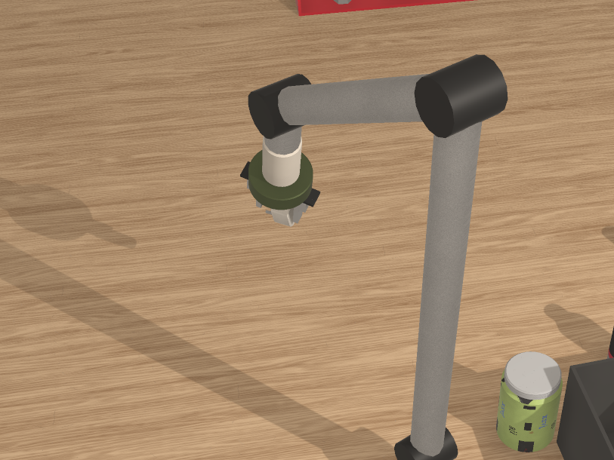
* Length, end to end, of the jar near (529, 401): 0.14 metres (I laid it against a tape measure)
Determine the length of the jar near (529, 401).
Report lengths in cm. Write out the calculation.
True size = 14.0 cm (from the question)
So the length is 14.0 cm.
